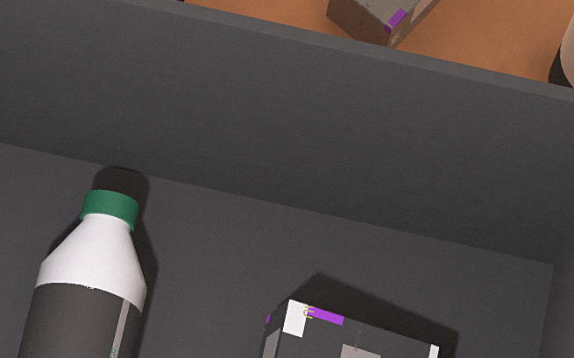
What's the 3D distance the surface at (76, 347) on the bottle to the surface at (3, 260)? 0.3 feet.
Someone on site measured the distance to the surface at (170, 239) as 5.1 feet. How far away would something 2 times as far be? 10.2 feet.
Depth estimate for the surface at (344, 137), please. 4.8 feet.
